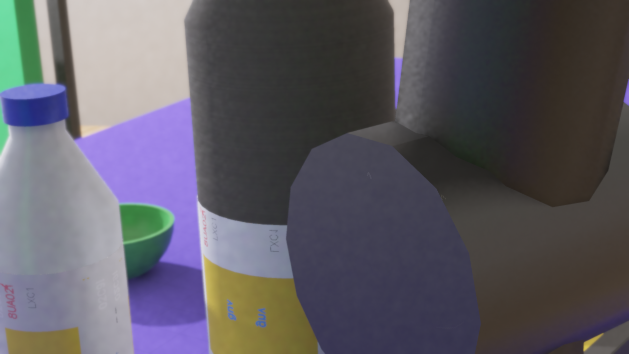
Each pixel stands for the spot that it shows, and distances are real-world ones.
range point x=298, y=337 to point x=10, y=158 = 162 millimetres
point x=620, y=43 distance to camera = 326 millimetres
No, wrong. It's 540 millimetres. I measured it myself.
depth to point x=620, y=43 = 540 millimetres
